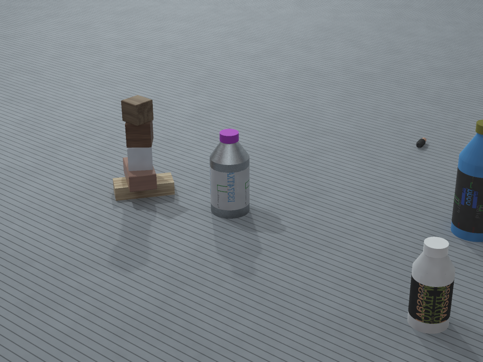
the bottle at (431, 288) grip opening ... 2in
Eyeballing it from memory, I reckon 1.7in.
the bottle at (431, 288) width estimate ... 2in
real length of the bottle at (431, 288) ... 4.8in
